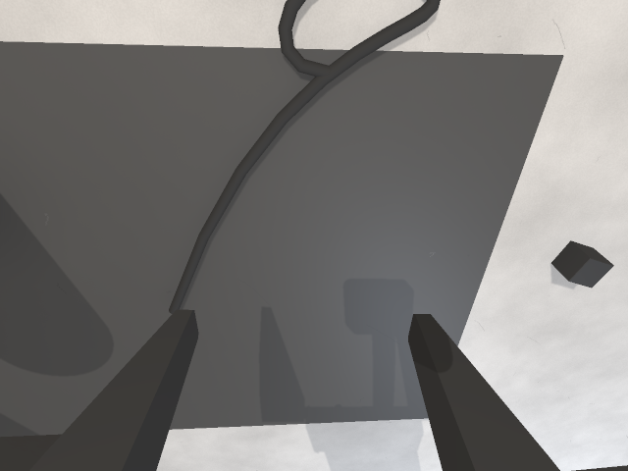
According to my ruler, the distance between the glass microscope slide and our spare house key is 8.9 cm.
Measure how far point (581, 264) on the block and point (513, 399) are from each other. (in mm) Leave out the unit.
170
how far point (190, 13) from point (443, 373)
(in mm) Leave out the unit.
168
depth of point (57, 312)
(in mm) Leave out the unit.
241
